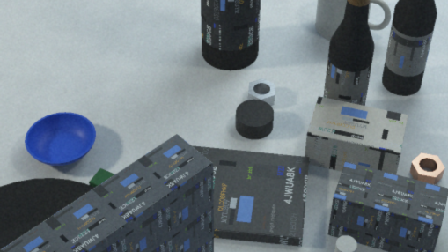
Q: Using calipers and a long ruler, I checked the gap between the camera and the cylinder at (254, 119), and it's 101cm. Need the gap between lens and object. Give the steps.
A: Distance ≈ 101.0 cm (your figure)
There's nothing to calculate: the depth is 101.0 cm.
